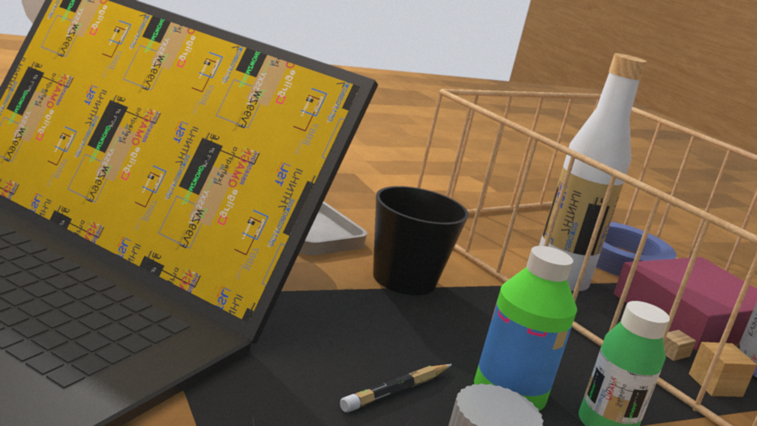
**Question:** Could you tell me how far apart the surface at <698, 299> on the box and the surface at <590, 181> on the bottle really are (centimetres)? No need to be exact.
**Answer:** Approximately 15 cm

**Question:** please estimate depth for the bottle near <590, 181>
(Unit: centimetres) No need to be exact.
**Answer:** Approximately 78 cm

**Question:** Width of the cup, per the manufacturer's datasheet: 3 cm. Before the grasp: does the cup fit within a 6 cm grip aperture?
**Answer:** Yes

